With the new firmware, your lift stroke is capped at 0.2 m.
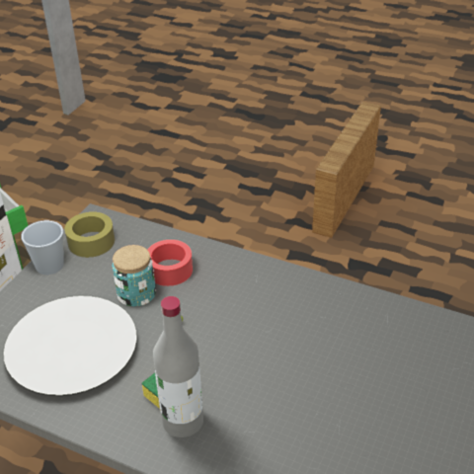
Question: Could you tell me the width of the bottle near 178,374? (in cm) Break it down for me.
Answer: Depth ≈ 124.2 cm
Opposite edges: (155, 368), (198, 364)
Size in the image = sqrt((198 - 155)^2 + (368 - 364)^2) = 43 px
Focal length ≈ 750 px
True size = depth * size in the image / focal length = 124.2 * 43 / 750 = 7.1 cm
